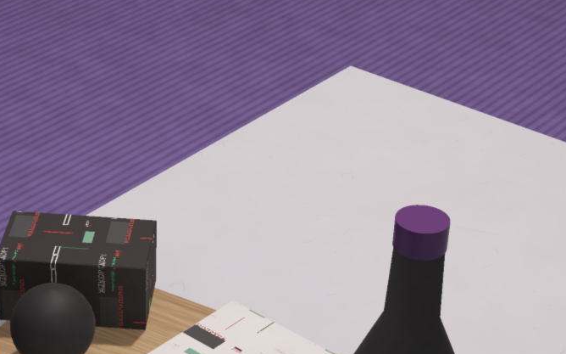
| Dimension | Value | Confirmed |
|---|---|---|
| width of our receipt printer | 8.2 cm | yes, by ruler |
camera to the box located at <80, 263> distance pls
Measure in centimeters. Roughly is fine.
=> 119 cm
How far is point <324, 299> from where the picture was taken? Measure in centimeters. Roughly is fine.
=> 128 cm
